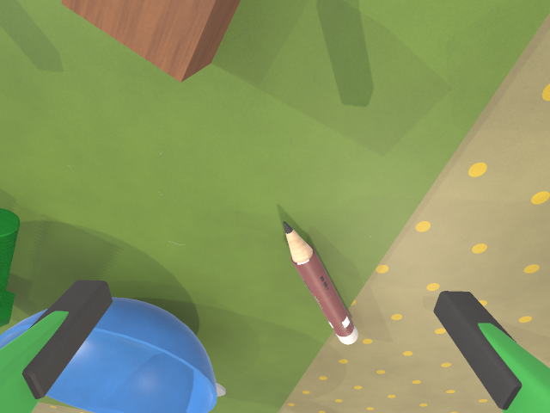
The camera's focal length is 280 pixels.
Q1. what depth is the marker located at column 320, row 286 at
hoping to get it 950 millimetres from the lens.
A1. ~160 millimetres

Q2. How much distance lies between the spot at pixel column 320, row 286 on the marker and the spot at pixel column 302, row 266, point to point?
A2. ~20 millimetres

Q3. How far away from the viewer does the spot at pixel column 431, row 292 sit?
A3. ~180 millimetres

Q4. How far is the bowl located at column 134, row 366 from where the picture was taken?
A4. ~245 millimetres

